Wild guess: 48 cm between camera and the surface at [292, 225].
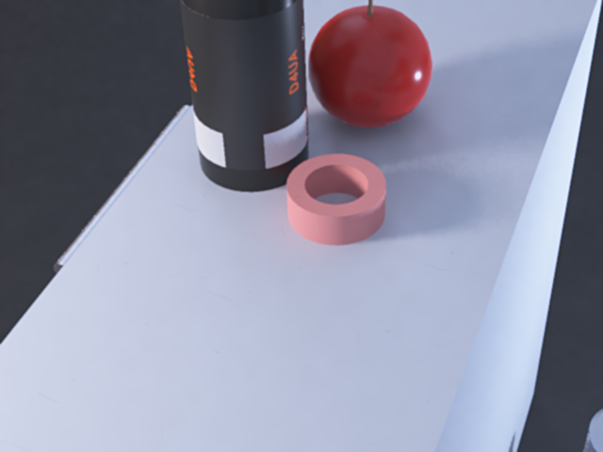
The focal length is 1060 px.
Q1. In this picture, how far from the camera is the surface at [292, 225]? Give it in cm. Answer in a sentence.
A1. I'd estimate 53.9 centimeters.

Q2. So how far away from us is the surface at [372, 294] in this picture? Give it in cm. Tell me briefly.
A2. Roughly 50.2 centimeters.

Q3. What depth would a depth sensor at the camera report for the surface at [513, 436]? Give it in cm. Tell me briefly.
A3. About 88 centimeters.

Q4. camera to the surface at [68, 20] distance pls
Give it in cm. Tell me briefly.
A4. Approximately 155.9 centimeters.

